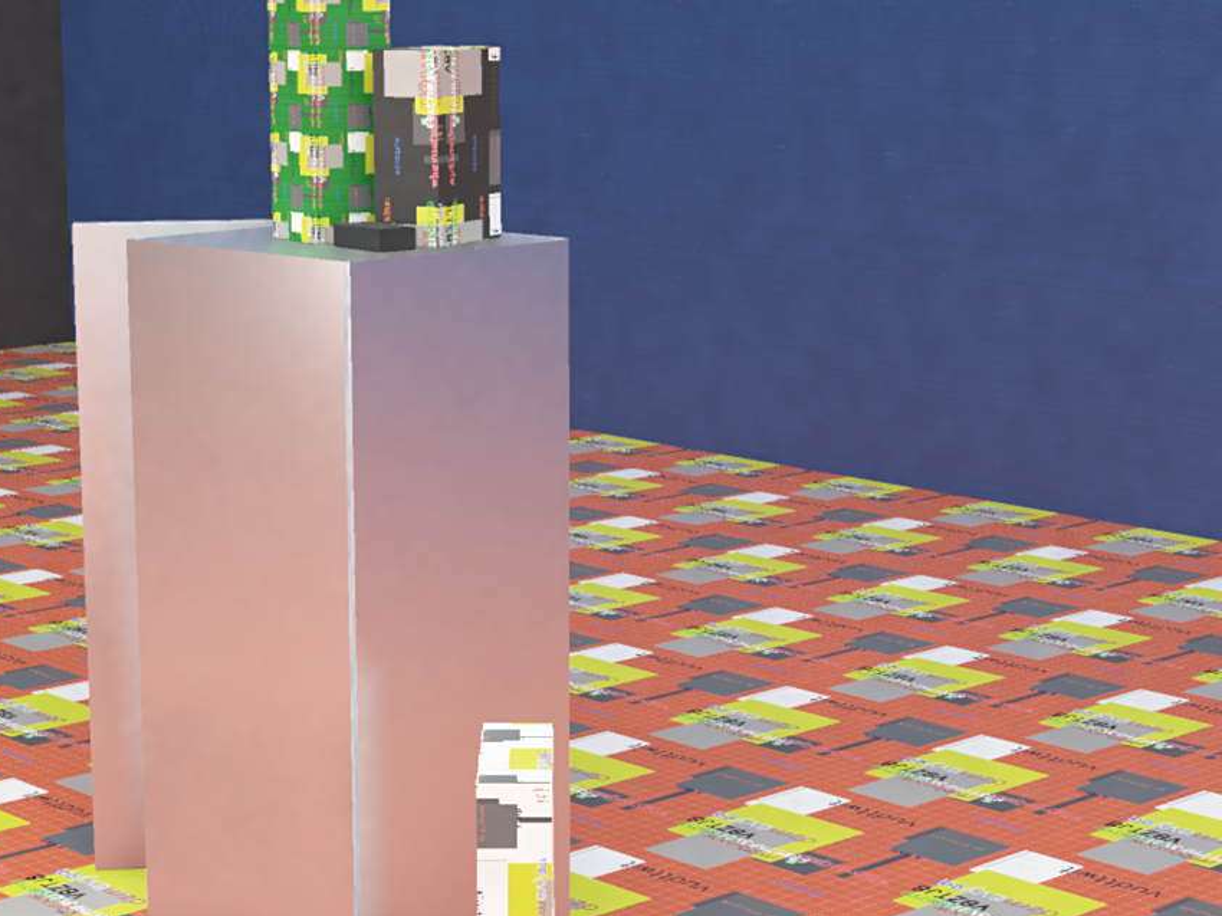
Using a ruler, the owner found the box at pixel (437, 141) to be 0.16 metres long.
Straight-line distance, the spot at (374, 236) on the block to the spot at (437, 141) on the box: 0.09 metres.
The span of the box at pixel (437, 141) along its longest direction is 0.16 metres.
